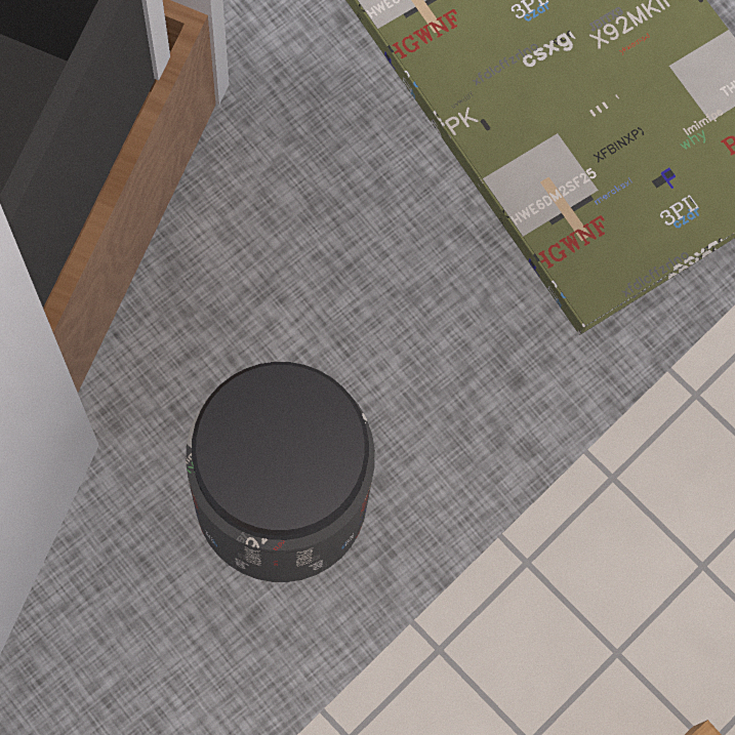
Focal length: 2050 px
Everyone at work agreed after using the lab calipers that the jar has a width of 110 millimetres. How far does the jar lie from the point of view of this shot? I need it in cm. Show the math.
Real size = 11.0 cm (from the question)
Edge pixels: (187, 472), (373, 472)
Size in pixels = 373 − 187 = 186 px
Distance from the camera = focal length × real size ÷ size in pixels = 2050 × 11.0 ÷ 186 = 121.2 cm
